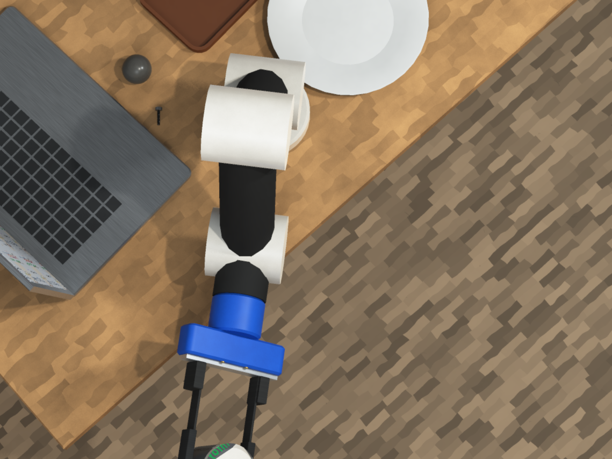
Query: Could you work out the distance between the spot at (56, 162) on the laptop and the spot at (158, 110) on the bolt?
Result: roughly 0.15 meters
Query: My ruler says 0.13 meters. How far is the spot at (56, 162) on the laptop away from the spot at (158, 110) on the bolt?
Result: 0.13 meters
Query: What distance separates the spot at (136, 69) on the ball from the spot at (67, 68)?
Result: roughly 0.09 meters
